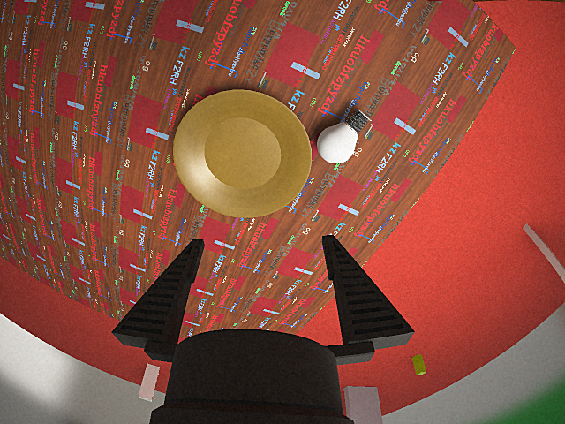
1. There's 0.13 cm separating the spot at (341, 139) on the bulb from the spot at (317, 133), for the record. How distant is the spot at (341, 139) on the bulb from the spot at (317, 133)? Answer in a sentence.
Roughly 5.3 cm. The 0.13 cm figure must have the wrong number or unit.
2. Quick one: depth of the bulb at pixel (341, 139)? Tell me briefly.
32.1 cm, roughly.
